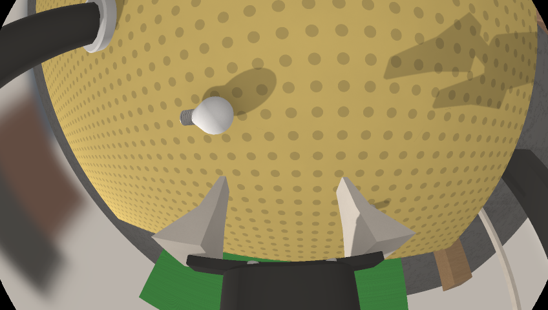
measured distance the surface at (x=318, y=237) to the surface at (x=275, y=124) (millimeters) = 215
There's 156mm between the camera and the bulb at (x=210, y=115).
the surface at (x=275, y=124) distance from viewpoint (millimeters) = 190
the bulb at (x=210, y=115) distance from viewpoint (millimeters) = 156
